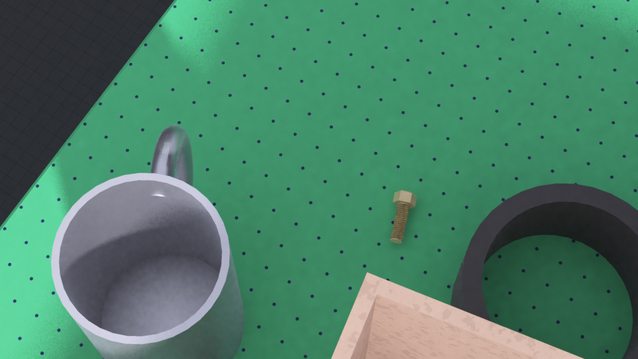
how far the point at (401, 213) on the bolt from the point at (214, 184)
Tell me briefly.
Roughly 9.2 centimetres.

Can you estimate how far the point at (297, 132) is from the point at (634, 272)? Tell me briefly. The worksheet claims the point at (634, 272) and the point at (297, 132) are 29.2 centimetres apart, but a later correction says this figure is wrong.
Around 17.2 centimetres, point to point.

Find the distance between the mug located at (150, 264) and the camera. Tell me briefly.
It's roughly 58 centimetres from the lens.

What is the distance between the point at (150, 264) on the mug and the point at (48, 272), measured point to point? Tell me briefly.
roughly 4.9 centimetres

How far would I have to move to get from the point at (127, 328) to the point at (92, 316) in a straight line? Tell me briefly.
About 2.8 centimetres apart.

